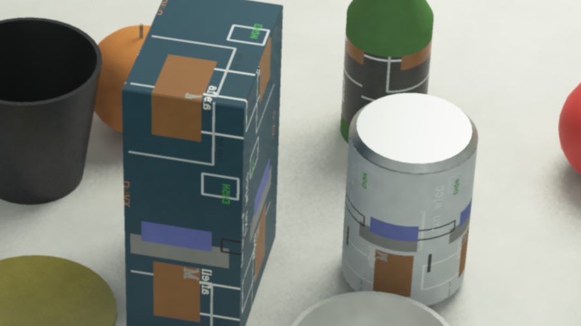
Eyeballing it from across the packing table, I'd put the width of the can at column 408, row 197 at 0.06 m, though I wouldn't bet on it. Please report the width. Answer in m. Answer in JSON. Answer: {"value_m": 0.07}
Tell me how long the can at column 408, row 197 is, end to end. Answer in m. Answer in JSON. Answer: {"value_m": 0.12}
